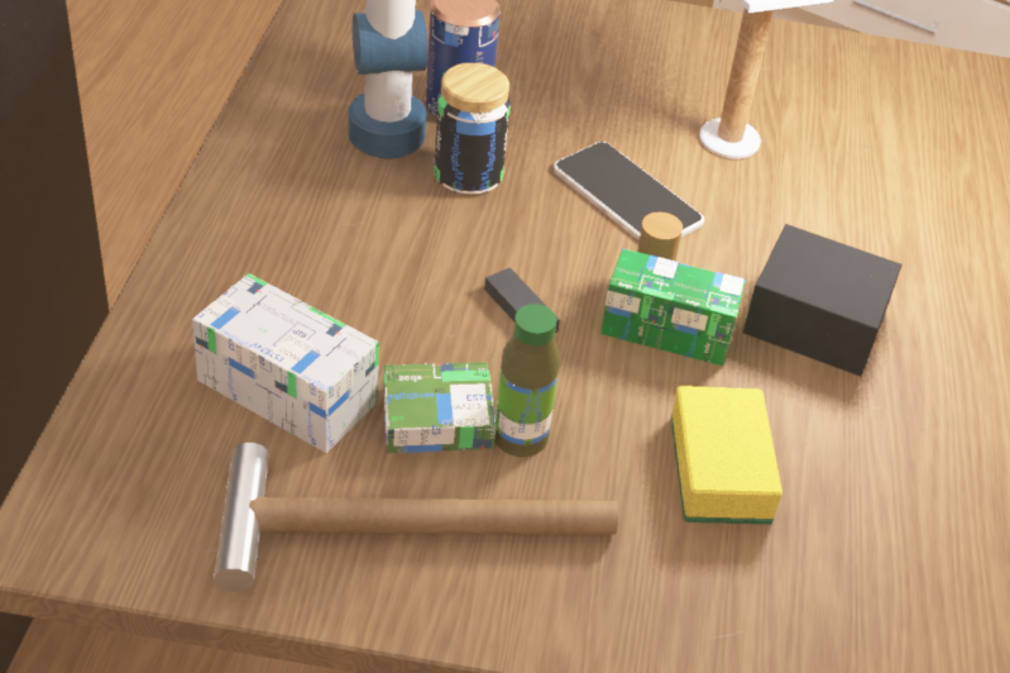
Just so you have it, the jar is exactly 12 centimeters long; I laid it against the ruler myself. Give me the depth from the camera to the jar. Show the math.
Actual size ≈ 12.0 cm (from the question)
Edges: (468, 194), (476, 64)
Size in pixels = √((476 − 468)² + (194 − 64)²) = 130 px
Focal length ≈ 1440 px
Distance = focal length × actual size / size in pixels = 1440 × 12.0 / 130 = 132.9 cm
